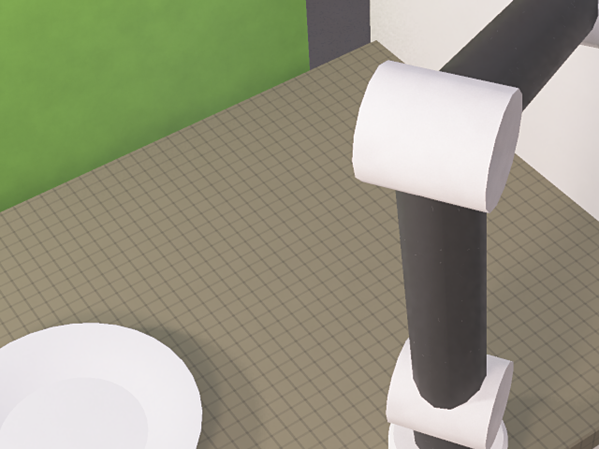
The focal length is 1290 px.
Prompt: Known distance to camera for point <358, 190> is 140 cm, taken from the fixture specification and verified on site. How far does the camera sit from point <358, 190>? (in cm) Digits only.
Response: 140

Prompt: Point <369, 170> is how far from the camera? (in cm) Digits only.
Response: 80.3

